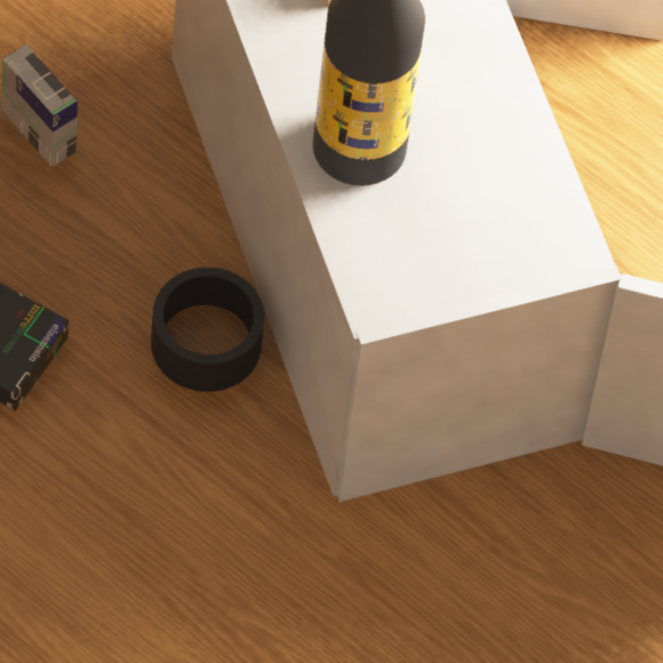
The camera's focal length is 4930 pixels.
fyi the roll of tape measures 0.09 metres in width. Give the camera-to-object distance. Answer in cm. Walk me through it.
Actual size = 9.0 cm (your figure)
Edges: (152, 325), (262, 333)
Size in the image = √((262 − 152)² + (333 − 325)²) = 110 px
Distance = focal length × actual size ÷ size in the image = 4930 × 9.0 ÷ 110 = 403.4 cm
